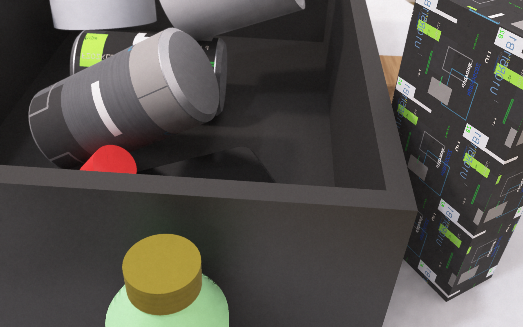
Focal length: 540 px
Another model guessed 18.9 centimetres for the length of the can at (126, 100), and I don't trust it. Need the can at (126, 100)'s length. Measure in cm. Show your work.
Depth ≈ 37.6 cm
Endpoints: (38, 146), (211, 63)
Span in the image = √((211 - 38)² + (146 - 63)²) = 192 px
Actual span = depth × span in the image / focal length = 37.6 × 192 / 540 = 13.4 cm
